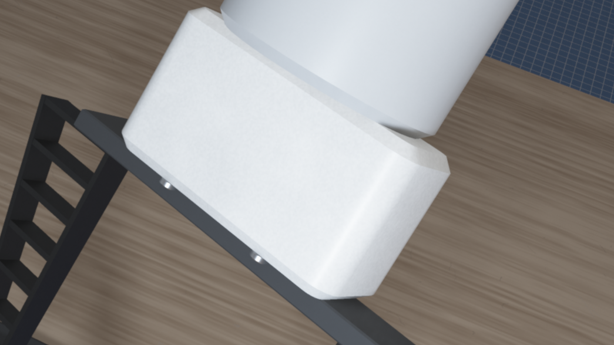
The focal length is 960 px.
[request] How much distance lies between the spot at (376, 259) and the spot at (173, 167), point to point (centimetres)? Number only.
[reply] 5.8
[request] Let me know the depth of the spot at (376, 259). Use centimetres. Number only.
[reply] 23.5
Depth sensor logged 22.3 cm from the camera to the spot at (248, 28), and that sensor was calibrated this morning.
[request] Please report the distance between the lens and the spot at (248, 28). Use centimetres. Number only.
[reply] 22.3
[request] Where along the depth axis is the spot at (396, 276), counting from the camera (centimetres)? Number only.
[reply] 59.9
